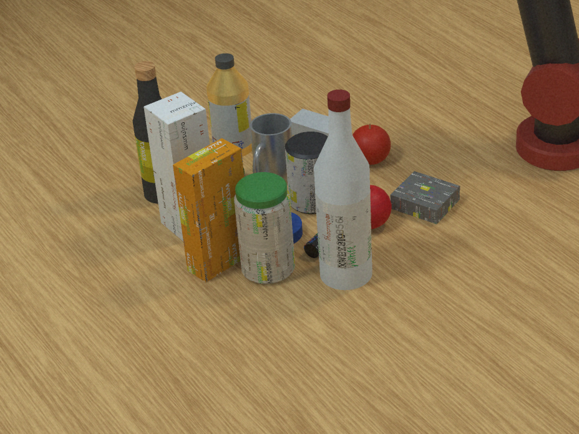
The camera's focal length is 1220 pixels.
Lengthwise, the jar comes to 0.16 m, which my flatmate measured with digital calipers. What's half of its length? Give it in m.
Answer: 0.08
